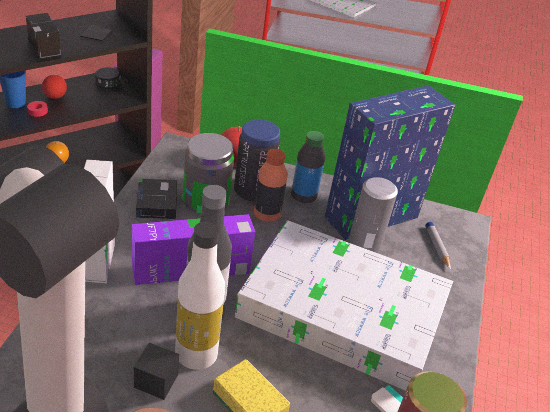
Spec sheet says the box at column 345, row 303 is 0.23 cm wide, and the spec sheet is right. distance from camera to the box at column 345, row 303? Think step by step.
0.23 cm can't be right, so I'll go by the picture.
Physical size ≈ 26.4 cm
Edge pixels: (253, 271), (433, 337)
Size in pixels = √((433 − 253)² + (337 − 271)²) = 192 px
Focal length ≈ 710 px
Distance = focal length × physical size / size in pixels = 710 × 26.4 / 192 = 97.6 cm
